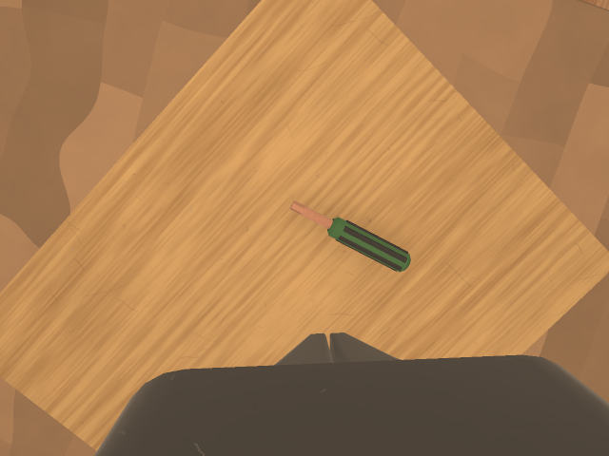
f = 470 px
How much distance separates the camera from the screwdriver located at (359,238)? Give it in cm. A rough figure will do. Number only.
39
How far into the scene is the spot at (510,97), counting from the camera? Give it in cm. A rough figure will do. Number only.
39
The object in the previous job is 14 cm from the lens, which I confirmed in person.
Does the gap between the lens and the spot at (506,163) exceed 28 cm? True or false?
True.
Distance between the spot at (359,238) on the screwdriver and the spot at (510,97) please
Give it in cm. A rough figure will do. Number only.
17
